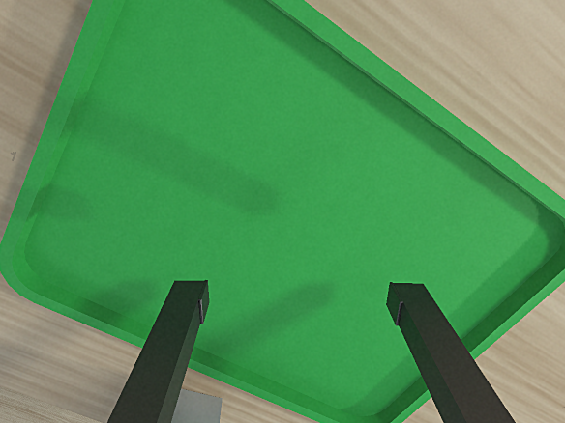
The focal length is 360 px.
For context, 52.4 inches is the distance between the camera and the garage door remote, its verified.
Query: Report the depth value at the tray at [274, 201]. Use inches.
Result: That's 6.6 inches.
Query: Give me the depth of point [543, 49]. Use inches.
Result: 5.9 inches, roughly.
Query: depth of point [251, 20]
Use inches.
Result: That's 5.4 inches.
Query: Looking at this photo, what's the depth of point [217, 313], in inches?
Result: Looks like 7.6 inches.
